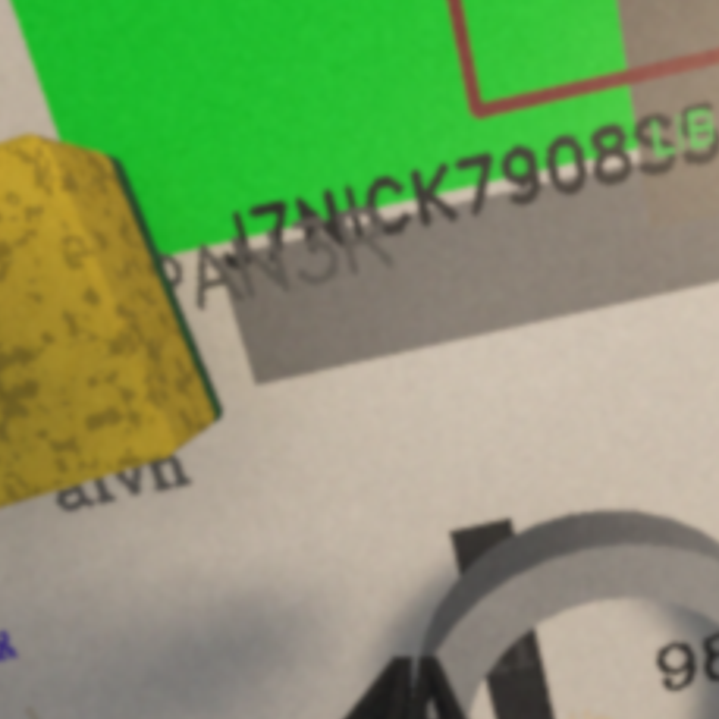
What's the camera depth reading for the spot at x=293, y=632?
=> 197 millimeters
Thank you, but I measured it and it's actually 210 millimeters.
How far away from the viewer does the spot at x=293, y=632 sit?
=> 210 millimeters
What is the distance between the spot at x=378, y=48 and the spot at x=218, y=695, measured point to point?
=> 177 millimeters
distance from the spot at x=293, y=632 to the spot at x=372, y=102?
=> 141 millimeters
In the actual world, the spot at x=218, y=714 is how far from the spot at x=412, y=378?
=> 115 millimeters
